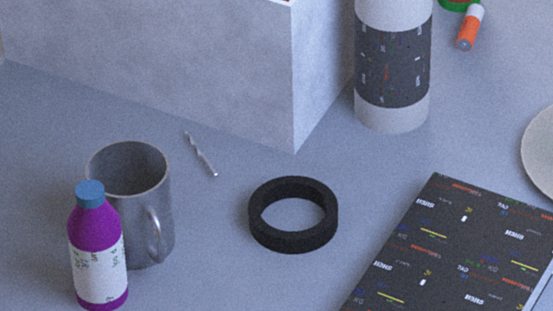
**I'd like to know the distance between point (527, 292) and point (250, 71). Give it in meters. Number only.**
0.41

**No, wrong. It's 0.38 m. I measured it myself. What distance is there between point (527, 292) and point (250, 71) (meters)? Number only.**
0.38

